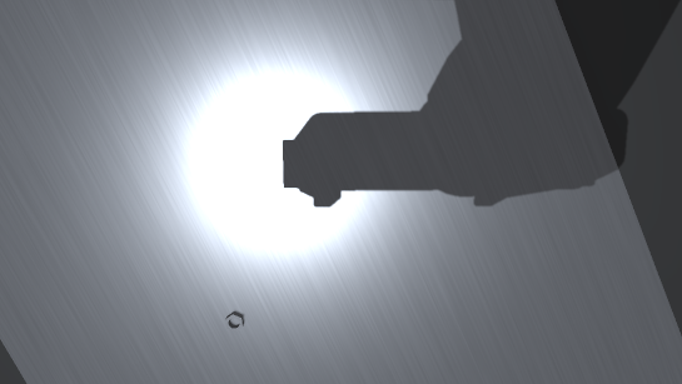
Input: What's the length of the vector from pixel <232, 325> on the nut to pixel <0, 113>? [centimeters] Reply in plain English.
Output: approx 17.6 centimeters
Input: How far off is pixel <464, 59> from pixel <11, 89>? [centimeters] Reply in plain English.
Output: Around 24.8 centimeters.
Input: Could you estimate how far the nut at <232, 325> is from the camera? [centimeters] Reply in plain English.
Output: The depth is 32.9 centimeters.
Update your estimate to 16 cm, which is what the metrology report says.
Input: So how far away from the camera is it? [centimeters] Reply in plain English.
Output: 16 centimeters, as you mentioned.
